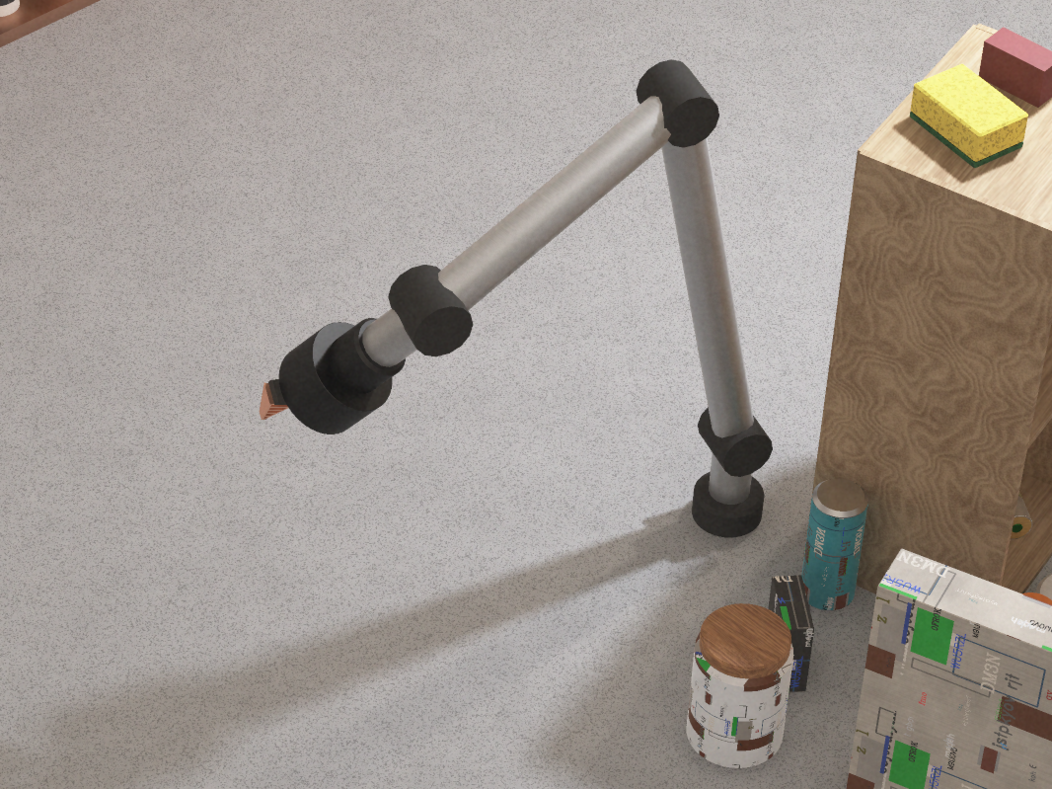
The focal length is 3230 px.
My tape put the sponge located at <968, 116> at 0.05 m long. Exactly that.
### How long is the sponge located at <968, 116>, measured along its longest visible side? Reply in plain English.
The longest visible dimension of the sponge located at <968, 116> is 0.05 m.

